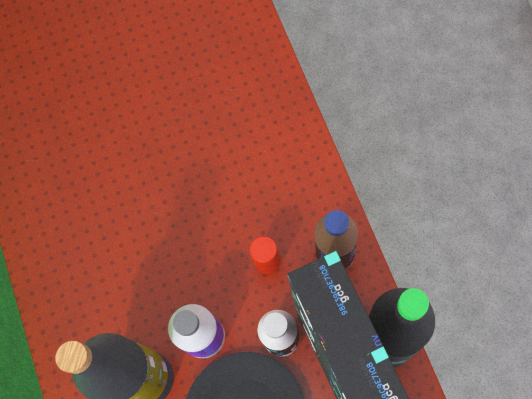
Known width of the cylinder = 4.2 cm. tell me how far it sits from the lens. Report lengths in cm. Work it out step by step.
Physical size = 4.2 cm (as stated)
Opposite edges: (252, 259), (277, 250)
Apparent size = sqrt((277 - 252)^2 + (259 - 250)^2) = 27 px
Focal length: about 720 px
Depth = focal length * physical size / apparent size = 720 * 4.2 / 27 = 112.0 cm
